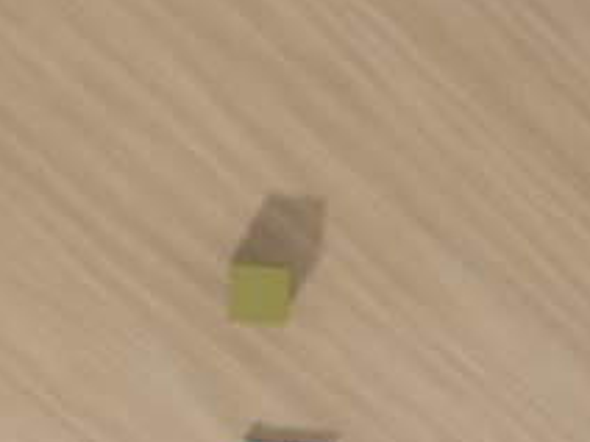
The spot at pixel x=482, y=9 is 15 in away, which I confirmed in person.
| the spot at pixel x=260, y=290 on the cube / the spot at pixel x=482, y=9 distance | 6.9 in |
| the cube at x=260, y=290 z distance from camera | 13.7 in |
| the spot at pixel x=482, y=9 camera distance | 15 in |
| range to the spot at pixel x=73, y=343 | 14.6 in |
